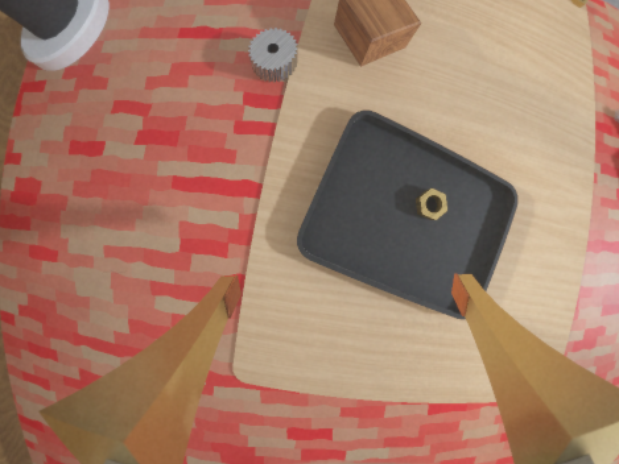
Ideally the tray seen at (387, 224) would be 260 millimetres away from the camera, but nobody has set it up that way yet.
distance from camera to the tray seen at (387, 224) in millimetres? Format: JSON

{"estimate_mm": 237}

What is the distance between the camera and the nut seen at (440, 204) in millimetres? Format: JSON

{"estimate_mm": 232}

